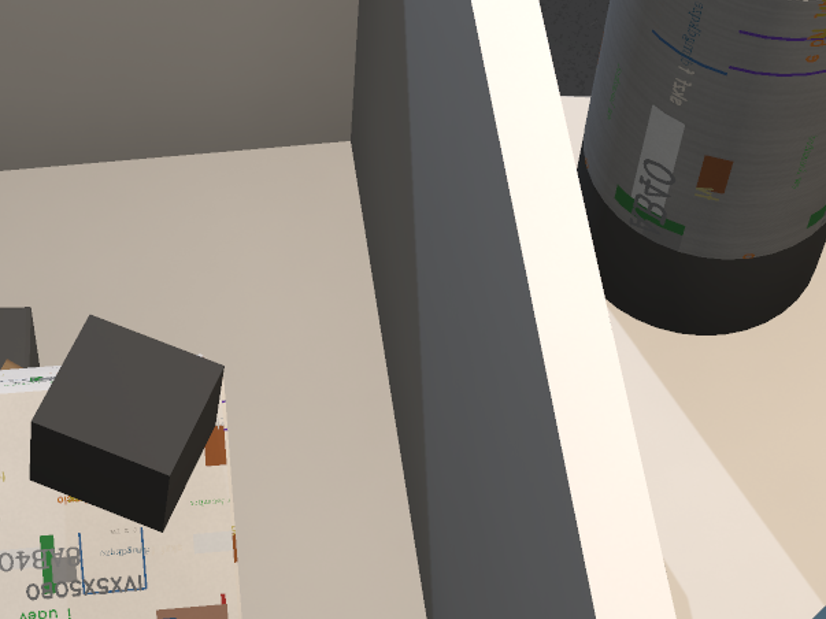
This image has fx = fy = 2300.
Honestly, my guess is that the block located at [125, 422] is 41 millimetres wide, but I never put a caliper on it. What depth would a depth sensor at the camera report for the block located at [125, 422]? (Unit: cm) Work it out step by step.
Physical size ≈ 3.4 cm
Endpoints: (49, 391), (201, 452)
Apparent size = √((201 − 49)² + (452 − 391)²) = 164 px
Depth = focal length × physical size / apparent size = 2300 × 3.4 / 164 = 47.7 cm
